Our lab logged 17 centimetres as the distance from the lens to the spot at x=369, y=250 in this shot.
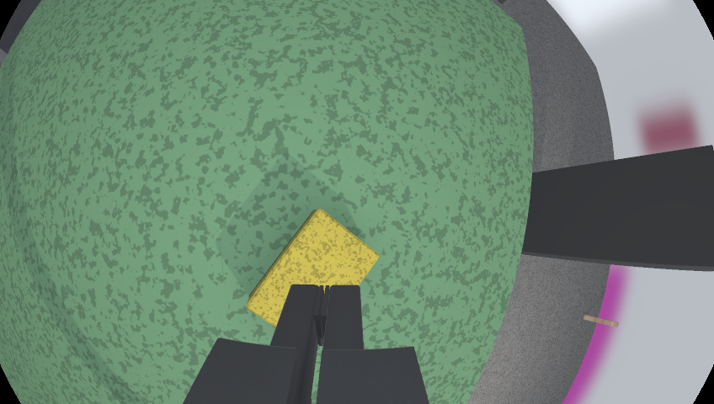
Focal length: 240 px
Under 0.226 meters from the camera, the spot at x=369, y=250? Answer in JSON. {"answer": true}
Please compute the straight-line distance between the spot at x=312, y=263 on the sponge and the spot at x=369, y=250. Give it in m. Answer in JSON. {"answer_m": 0.041}
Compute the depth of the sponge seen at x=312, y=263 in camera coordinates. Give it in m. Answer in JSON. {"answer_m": 0.157}
